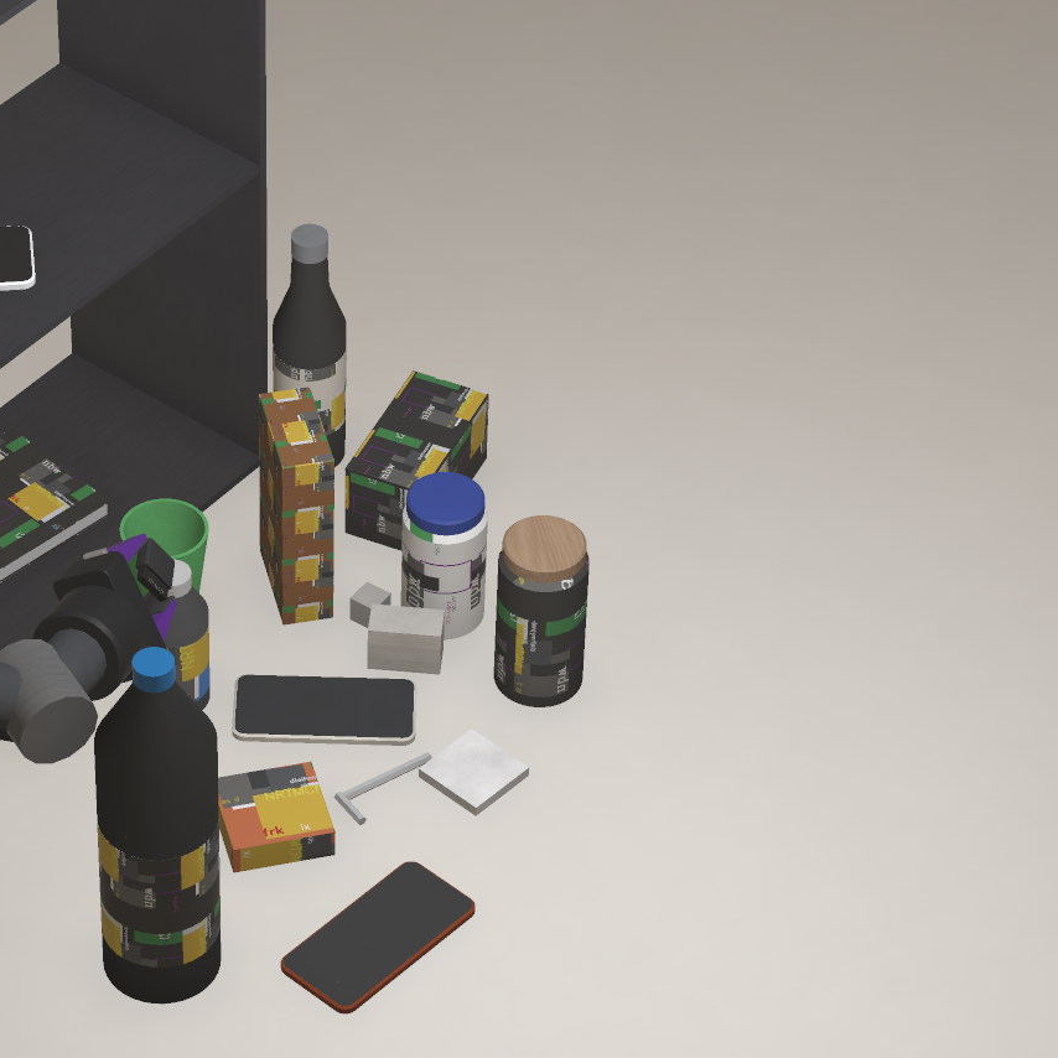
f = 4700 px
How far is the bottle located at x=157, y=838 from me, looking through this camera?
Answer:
about 3.35 m
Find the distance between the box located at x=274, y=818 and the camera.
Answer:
about 3.57 m
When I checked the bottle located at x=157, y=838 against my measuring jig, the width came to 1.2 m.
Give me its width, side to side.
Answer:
About 0.09 m, going by the photo. Is 1.2 m a typo?
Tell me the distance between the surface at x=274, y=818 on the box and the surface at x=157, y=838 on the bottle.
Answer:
about 0.24 m
